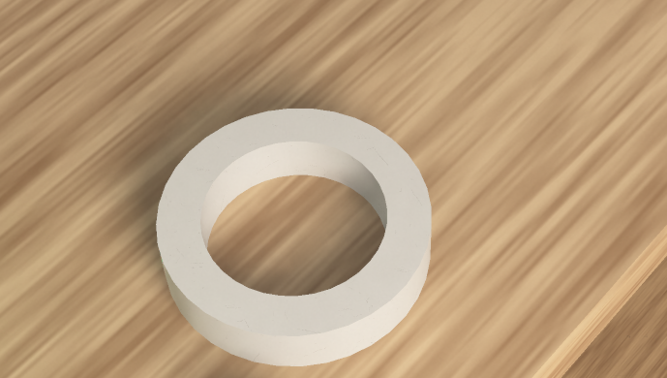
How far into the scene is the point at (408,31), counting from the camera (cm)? 66
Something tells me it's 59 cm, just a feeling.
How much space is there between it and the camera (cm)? 66
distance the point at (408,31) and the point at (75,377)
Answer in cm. 23
